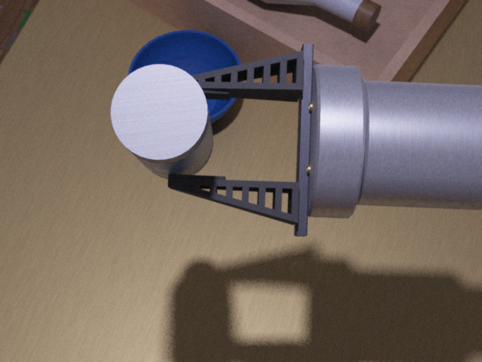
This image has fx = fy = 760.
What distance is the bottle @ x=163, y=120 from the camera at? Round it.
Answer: 35 centimetres
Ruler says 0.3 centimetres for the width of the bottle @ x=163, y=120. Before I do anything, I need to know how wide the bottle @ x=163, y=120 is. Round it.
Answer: Roughly 4 centimetres. The 0.3 centimetres figure must have the wrong number or unit.
